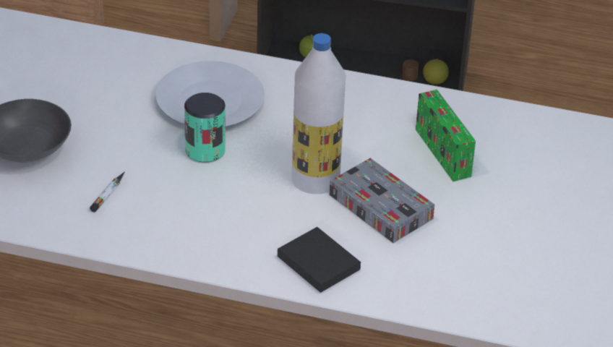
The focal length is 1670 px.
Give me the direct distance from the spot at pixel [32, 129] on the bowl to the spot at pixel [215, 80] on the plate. approximately 37 centimetres
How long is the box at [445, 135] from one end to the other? approximately 17 centimetres
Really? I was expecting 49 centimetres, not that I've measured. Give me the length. approximately 17 centimetres
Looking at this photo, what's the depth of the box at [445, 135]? approximately 301 centimetres
